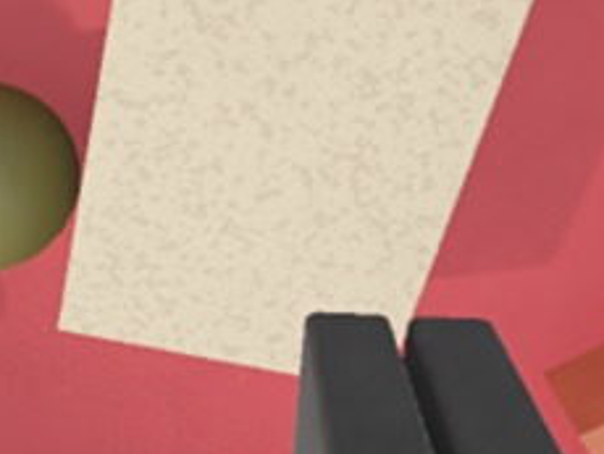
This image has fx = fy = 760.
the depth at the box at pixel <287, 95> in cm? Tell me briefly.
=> The depth is 18.4 cm.
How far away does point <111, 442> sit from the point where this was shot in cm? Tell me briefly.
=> 30.3 cm from the camera.
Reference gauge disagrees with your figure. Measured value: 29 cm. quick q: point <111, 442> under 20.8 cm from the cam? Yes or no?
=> No.
